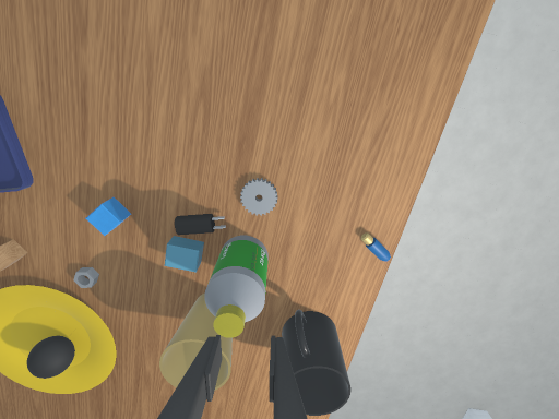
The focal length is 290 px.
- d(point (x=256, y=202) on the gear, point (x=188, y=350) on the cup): 22.2 cm
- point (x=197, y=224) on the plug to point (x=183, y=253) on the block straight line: 4.4 cm
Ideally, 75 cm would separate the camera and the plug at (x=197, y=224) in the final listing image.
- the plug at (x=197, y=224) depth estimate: 37.7 cm
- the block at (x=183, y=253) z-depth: 38.4 cm
